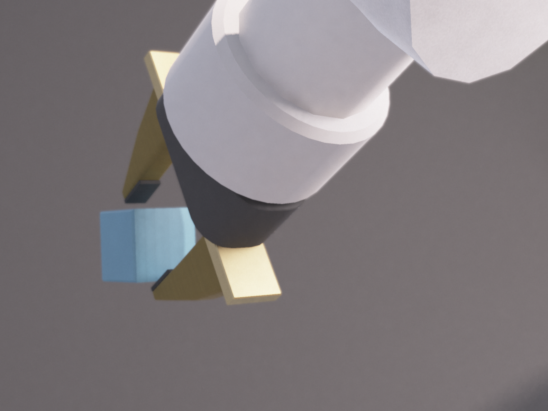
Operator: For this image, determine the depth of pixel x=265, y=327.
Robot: about 26.9 inches
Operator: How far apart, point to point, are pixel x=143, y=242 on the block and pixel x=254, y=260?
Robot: about 2.5 inches
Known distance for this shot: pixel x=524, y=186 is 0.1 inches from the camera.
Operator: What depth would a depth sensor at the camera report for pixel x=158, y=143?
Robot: about 17 inches
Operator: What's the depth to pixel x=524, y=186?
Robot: I think there's been a mix-up: it looks like 31.8 inches, not 0.1 inches.
